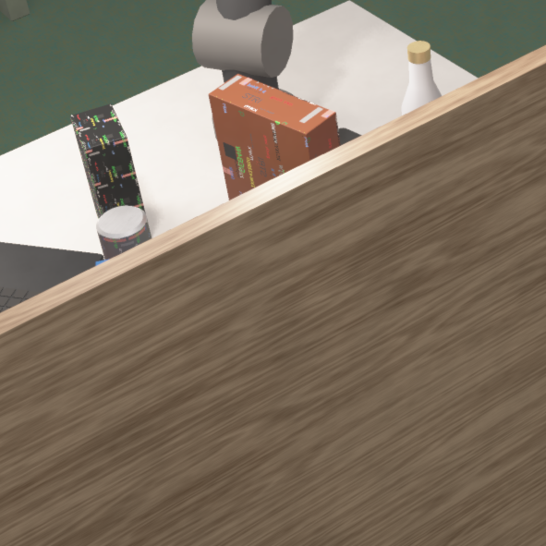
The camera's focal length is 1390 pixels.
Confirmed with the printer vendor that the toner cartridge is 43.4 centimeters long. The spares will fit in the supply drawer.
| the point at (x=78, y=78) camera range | 405.7 centimeters |
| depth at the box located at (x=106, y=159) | 184.8 centimeters |
